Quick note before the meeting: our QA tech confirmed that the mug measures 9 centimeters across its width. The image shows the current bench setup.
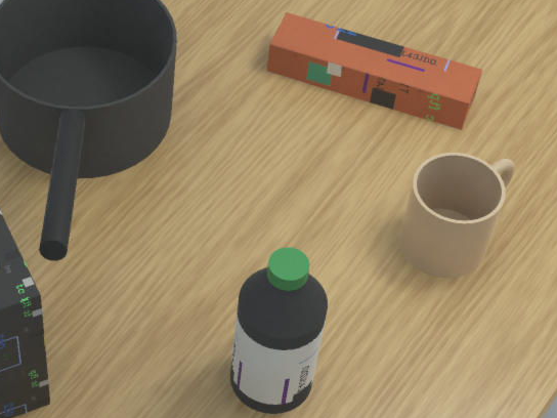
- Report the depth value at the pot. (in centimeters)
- 166 centimeters
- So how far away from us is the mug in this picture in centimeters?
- 152 centimeters
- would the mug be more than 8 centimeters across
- yes
